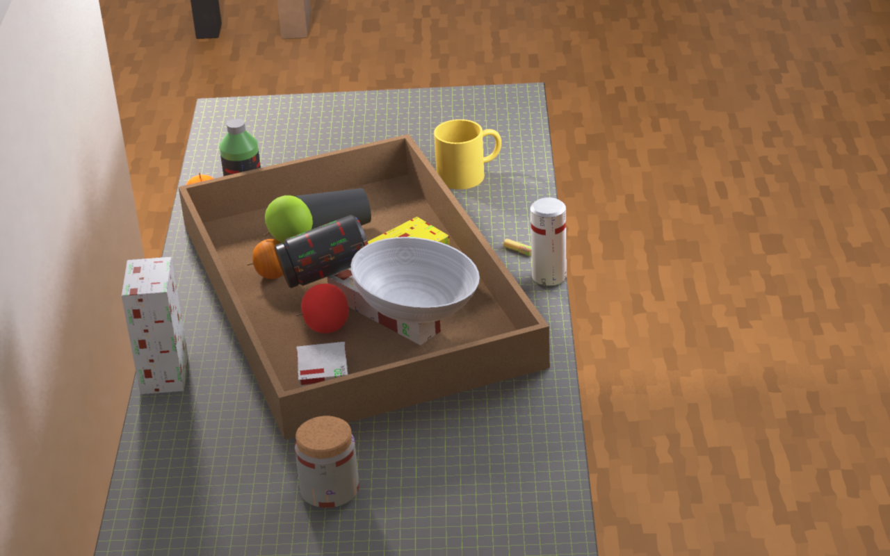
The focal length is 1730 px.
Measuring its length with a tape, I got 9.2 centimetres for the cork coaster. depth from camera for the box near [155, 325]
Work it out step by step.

True size ≈ 8.1 cm
Opposite edges: (128, 330), (182, 321)
Size in the image = √((182 - 128)² + (330 - 321)²) = 55 px
Distance from the camera = focal length × true size / size in the image = 1730 × 8.1 / 55 = 254.8 cm
